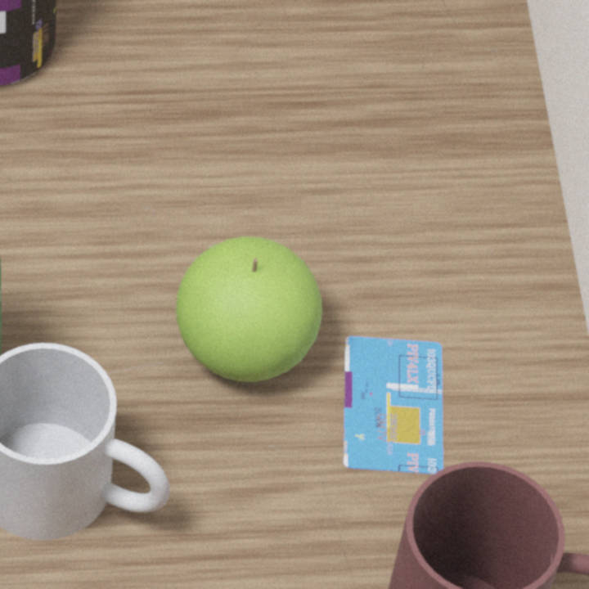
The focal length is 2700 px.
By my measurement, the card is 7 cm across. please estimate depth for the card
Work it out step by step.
Real size = 7.0 cm (your figure)
Edges: (344, 404), (441, 406)
Size in the image = sqrt((441 - 344)^2 + (406 - 404)^2) = 97 px
Distance = focal length * real size / size in the image = 2700 * 7.0 / 97 = 194.8 cm
